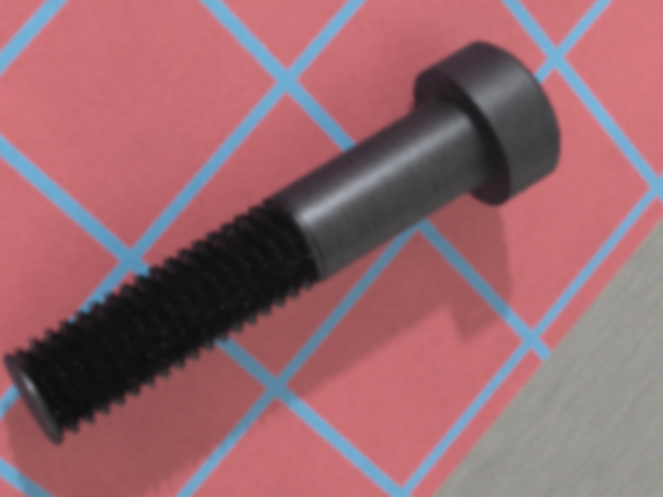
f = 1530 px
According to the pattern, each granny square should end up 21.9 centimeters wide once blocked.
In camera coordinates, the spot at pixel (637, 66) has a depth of 20.4 centimeters.
